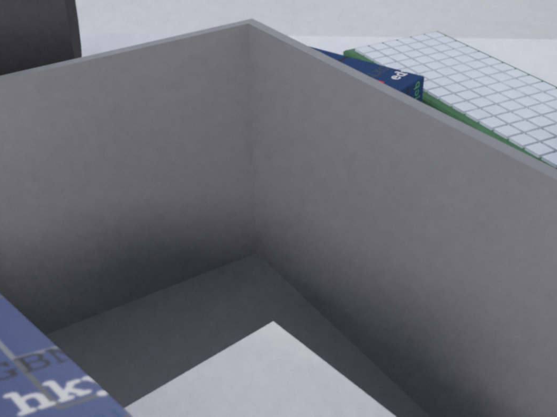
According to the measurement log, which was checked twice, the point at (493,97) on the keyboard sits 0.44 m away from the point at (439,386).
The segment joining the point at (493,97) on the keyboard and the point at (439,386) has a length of 0.44 m.
